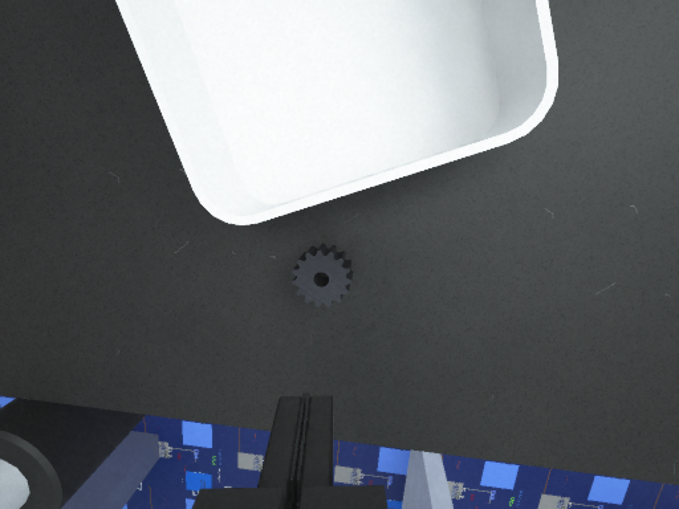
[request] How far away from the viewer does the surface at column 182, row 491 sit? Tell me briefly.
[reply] 138 cm or so.
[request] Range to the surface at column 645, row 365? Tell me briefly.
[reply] About 21 cm from the camera.
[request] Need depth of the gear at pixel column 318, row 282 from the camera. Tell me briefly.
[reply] About 20 cm.
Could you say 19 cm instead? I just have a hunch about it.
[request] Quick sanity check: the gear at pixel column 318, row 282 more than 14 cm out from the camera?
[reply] yes
